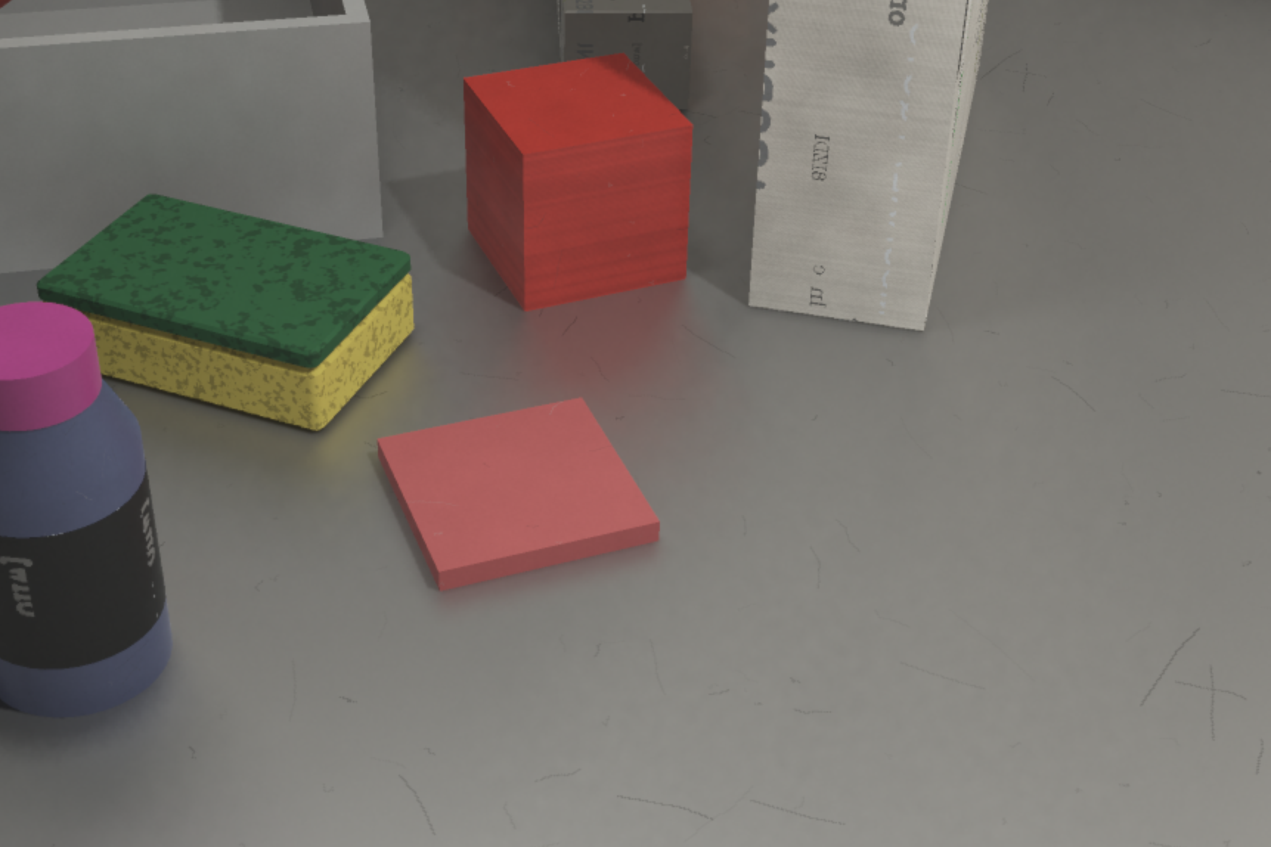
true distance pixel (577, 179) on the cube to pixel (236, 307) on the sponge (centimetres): 10.7
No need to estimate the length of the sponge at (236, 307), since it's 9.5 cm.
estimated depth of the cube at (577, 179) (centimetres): 54.4
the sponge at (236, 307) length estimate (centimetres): 9.5
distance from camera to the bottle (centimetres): 39
